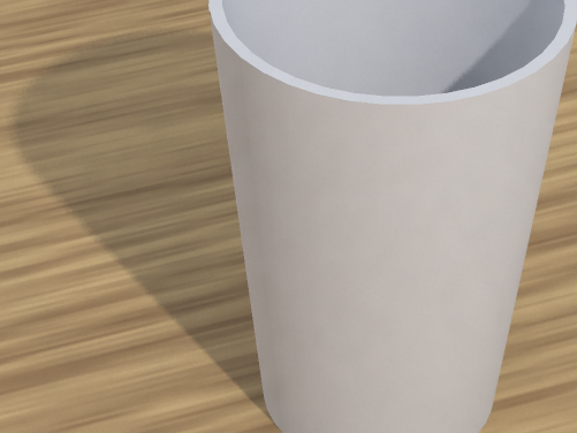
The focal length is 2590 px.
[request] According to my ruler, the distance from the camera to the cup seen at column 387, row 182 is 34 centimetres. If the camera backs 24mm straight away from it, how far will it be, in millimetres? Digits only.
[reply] 364
